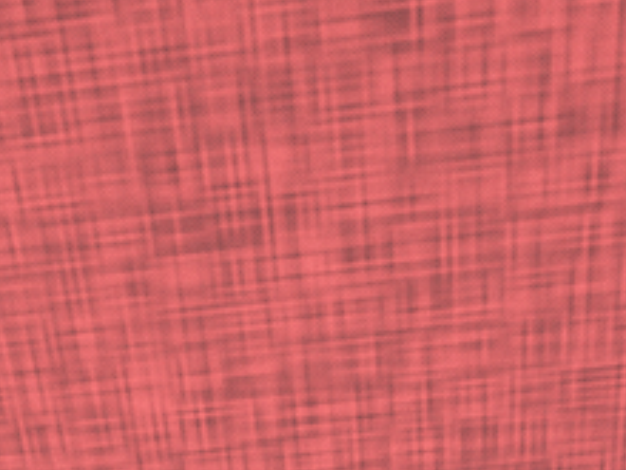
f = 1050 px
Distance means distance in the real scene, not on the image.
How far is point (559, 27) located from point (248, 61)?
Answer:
Close to 50 mm.
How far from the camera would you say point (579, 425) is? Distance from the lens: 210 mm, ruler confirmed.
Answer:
Depth: 210 mm.
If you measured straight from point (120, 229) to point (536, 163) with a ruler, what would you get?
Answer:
I get 73 mm.
